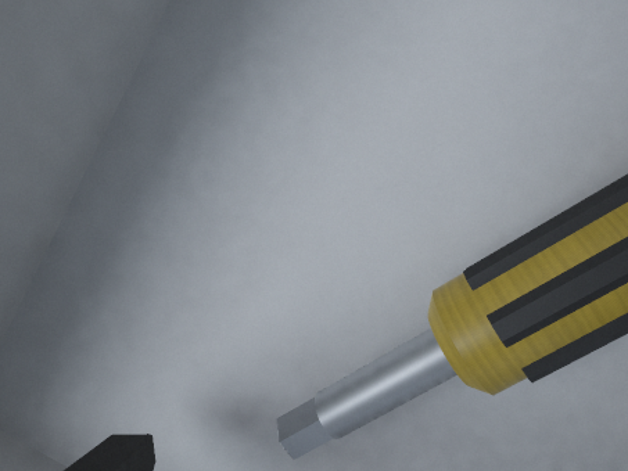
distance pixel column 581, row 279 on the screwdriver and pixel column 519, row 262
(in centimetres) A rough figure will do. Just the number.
1

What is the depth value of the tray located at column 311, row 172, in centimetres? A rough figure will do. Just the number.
10

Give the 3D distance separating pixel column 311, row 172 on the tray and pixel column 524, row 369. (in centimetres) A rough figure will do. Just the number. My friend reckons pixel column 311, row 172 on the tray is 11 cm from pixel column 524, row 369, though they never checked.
5

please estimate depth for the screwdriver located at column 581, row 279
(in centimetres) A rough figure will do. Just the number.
8

